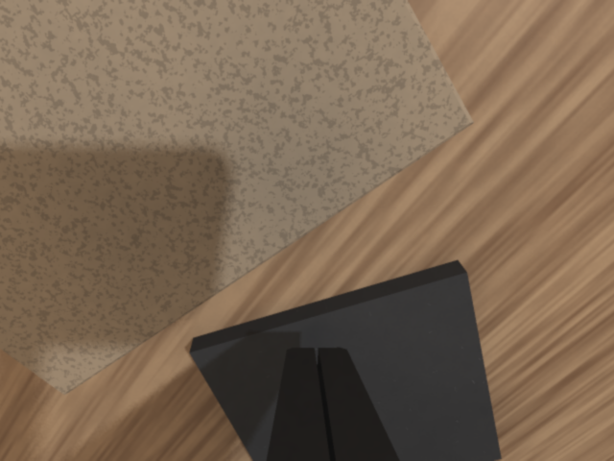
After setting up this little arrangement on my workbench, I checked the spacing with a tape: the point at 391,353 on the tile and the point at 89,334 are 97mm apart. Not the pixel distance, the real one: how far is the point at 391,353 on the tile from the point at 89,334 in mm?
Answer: 97mm.
